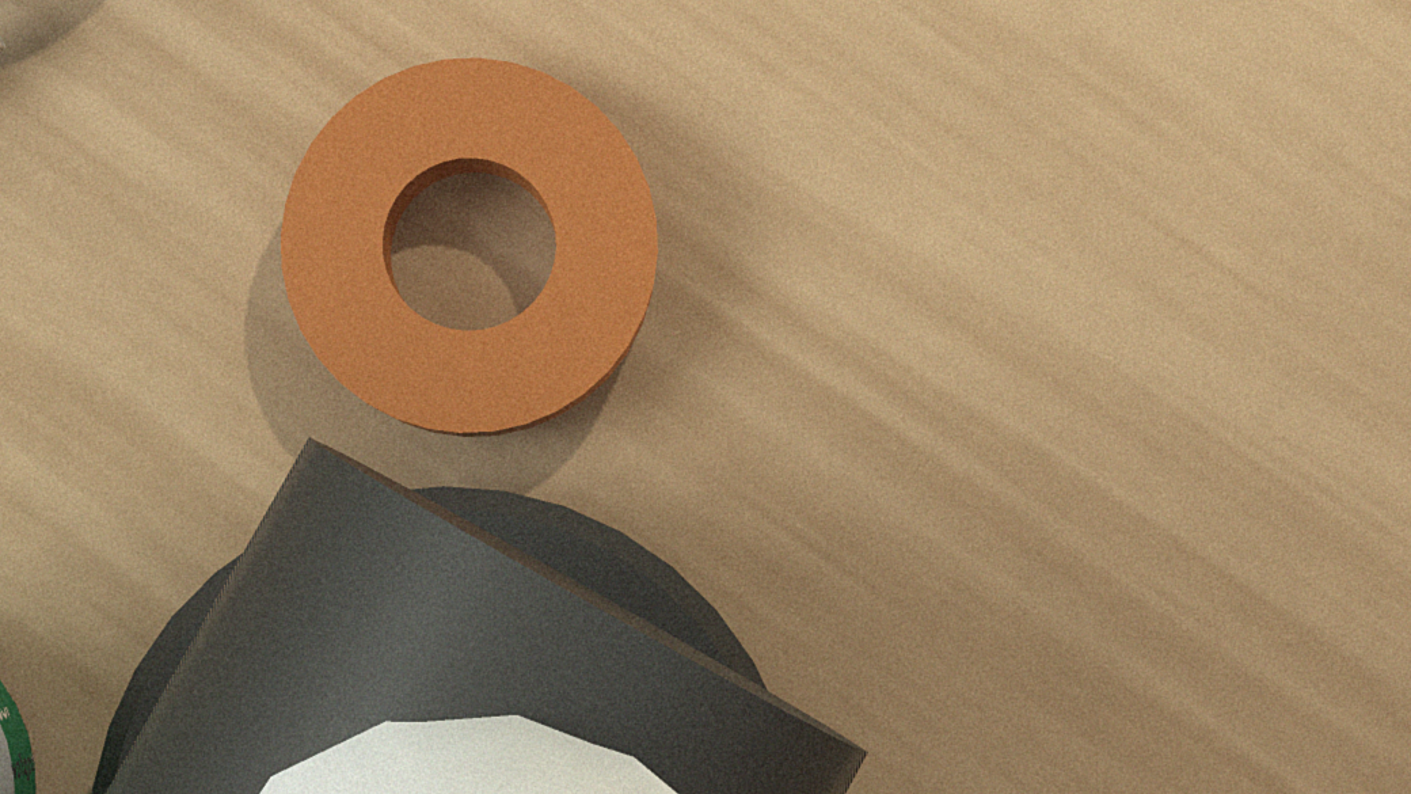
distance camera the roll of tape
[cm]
48.5cm
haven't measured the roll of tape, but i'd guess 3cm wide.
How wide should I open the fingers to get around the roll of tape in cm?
7cm
